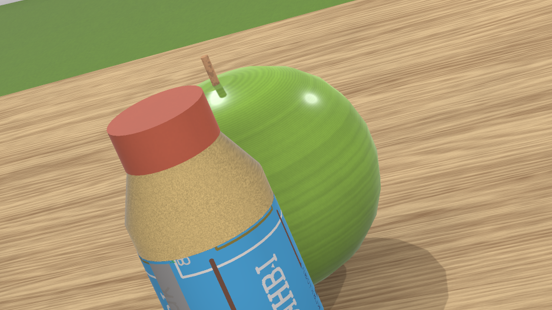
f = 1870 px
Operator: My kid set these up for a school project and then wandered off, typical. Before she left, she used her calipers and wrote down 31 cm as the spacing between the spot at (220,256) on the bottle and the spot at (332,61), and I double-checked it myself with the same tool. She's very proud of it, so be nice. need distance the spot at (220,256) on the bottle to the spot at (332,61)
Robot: 31 cm
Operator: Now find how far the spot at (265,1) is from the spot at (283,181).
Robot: roughly 405.7 cm
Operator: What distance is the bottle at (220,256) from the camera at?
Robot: roughly 53.7 cm
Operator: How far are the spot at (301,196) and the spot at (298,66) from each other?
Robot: roughly 26.9 cm
